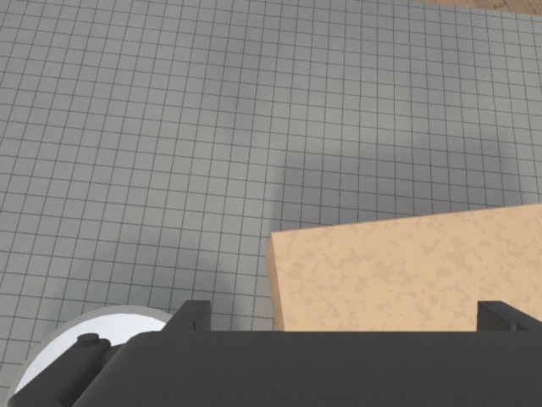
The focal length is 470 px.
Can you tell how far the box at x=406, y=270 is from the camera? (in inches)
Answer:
about 7.6 inches
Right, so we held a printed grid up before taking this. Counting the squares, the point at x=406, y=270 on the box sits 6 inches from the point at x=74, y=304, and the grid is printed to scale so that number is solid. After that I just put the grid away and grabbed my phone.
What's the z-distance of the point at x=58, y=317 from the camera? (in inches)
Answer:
about 8.6 inches
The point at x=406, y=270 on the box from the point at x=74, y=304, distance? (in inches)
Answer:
6 inches
